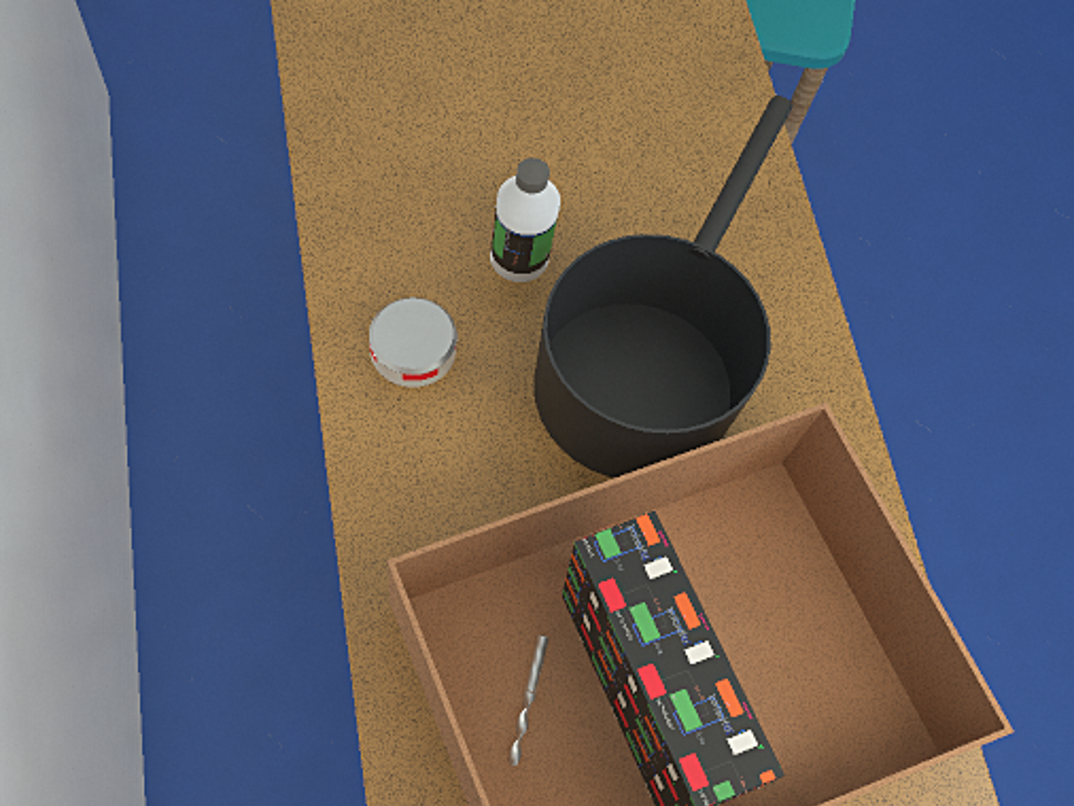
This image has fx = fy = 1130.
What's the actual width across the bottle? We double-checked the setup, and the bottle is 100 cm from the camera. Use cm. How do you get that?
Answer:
Depth ~ 100.0 cm (your figure)
Edges: (494, 216), (556, 223)
Span in the image = sqrt((556 - 494)**2 + (223 - 216)**2) = 62 px
True span = depth * span in the image / focal length = 100.0 * 62 / 1130 = 5.5 cm
